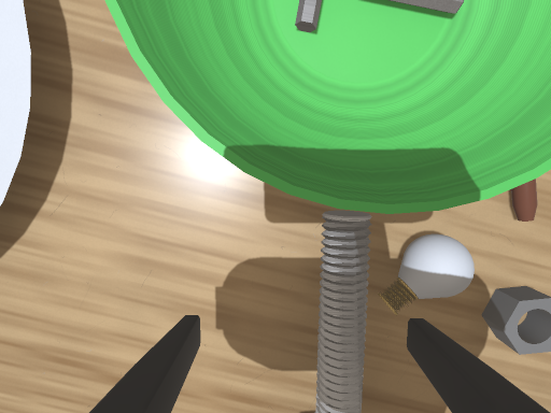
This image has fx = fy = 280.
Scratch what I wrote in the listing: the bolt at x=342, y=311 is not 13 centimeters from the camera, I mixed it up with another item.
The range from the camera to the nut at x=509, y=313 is 12.6 centimeters.
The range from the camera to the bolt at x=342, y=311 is 11.1 centimeters.
